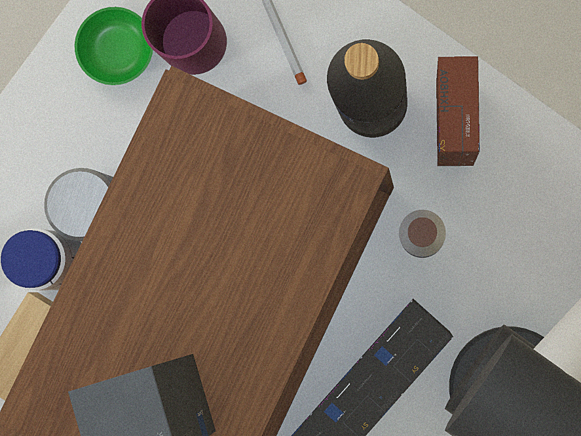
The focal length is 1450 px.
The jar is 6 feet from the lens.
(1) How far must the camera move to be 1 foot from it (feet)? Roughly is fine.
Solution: 5 feet
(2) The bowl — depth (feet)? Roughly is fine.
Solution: 7 feet
